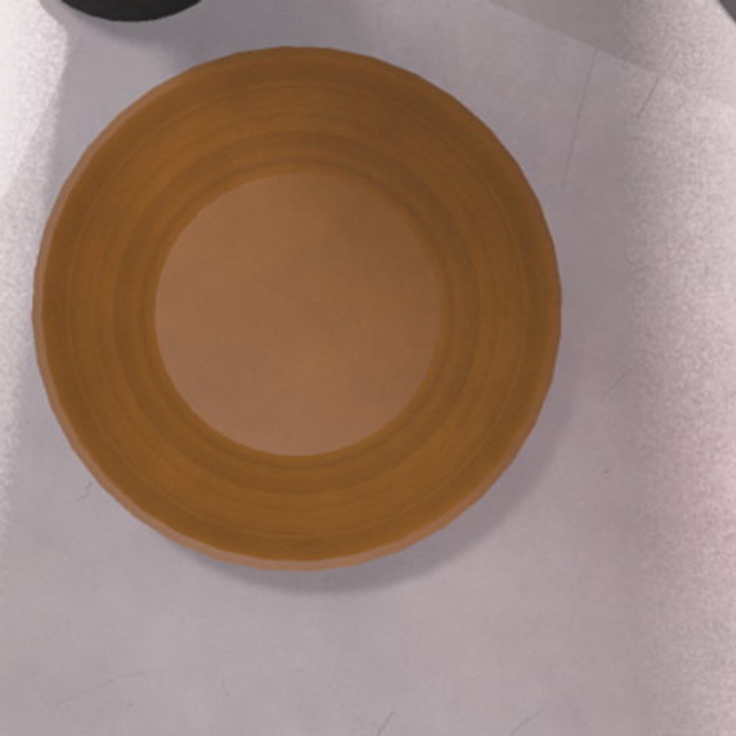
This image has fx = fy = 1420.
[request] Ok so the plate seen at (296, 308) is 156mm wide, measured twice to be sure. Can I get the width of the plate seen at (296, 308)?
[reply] 156mm
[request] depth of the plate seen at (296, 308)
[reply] 439mm
